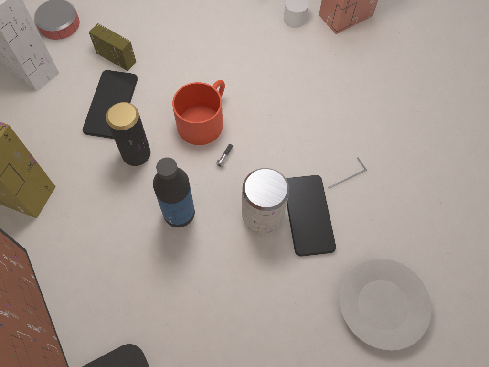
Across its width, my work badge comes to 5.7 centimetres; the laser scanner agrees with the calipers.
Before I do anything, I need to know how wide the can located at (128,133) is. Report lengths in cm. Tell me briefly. For the can located at (128,133), the width is 5.1 centimetres.
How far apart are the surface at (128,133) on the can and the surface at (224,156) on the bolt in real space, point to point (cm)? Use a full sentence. The surface at (128,133) on the can and the surface at (224,156) on the bolt are 18.6 centimetres apart.
